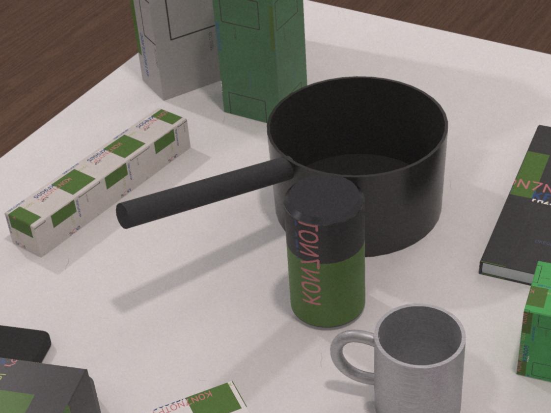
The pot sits 110.6 cm from the camera.
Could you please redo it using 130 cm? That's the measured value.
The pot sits 130 cm from the camera.
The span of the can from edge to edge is 7.6 cm.
